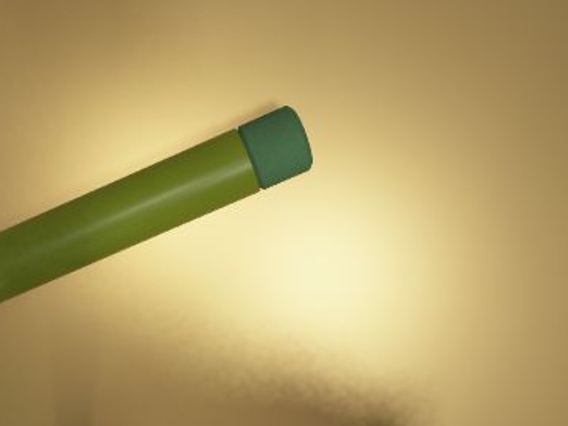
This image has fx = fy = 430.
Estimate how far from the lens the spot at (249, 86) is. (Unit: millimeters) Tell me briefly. Measured from the camera, the spot at (249, 86) is 108 millimetres away.
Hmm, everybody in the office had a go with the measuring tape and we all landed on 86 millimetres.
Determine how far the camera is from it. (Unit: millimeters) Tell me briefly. Measured from the camera, the spot at (249, 86) is 86 millimetres away.
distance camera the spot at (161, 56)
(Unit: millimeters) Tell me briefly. The spot at (161, 56) sits 83 millimetres from the camera.
